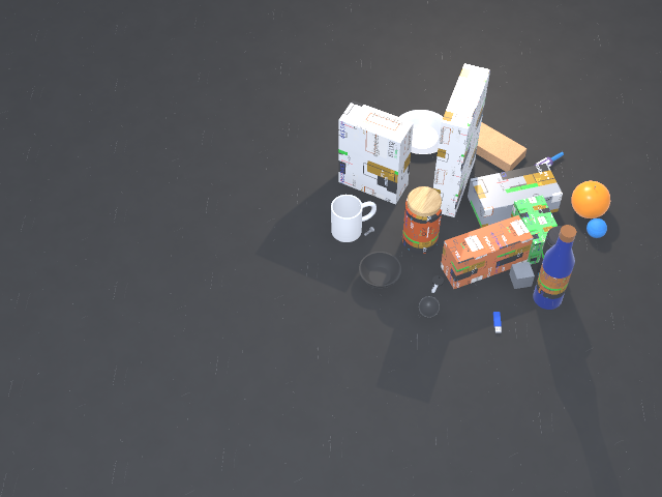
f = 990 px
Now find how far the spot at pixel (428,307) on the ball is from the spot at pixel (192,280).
about 50 cm

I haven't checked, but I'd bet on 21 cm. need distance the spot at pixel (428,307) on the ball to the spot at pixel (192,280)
about 50 cm

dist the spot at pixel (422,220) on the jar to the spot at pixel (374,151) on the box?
about 19 cm

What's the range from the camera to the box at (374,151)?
about 211 cm

